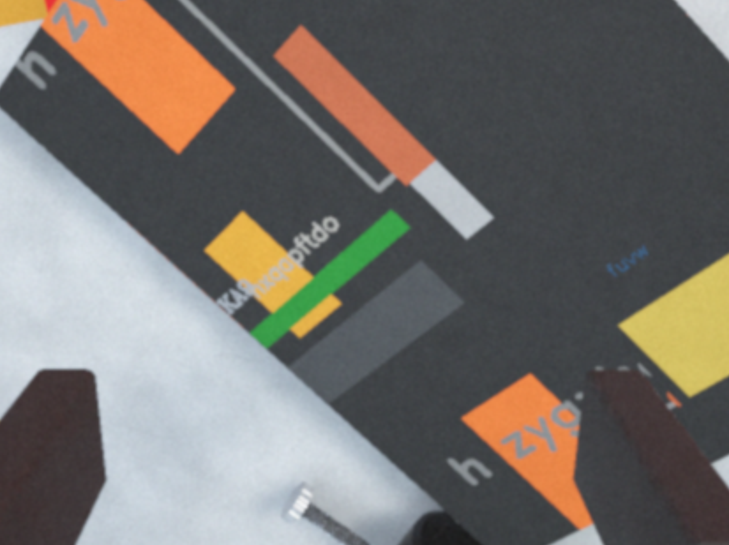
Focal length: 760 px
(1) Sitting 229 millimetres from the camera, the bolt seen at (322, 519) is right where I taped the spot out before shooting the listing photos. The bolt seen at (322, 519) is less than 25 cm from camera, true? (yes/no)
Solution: Yes
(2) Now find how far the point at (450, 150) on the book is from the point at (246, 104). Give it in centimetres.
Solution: 4.6 cm
